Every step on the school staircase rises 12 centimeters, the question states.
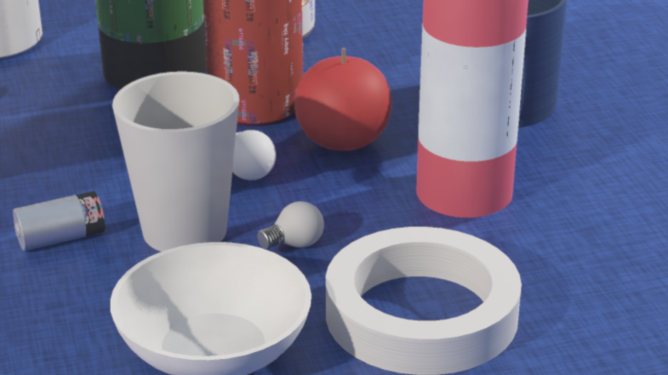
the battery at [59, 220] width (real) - 2.5 centimeters
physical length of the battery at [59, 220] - 5.3 centimeters
